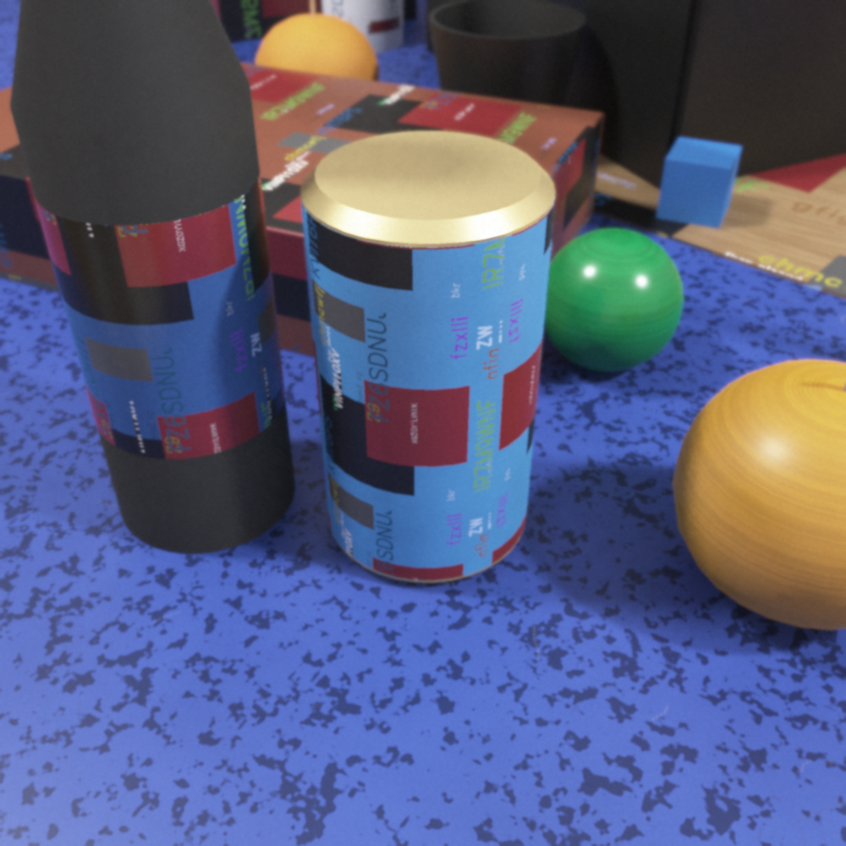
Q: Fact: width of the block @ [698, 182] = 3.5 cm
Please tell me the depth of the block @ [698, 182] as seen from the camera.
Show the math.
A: Physical size = 3.5 cm (as stated)
Edges: (662, 176), (731, 188)
Size in pixels = √((731 − 662)² + (188 − 176)²) = 70 px
Focal length ≈ 930 px
Distance from the camera = focal length × physical size ÷ size in pixels = 930 × 3.5 ÷ 70 = 46.5 cm
